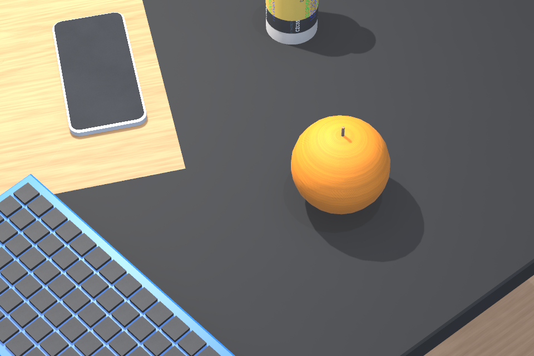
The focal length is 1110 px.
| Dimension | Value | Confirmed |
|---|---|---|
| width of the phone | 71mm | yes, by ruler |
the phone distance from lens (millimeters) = 1050
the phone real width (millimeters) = 71
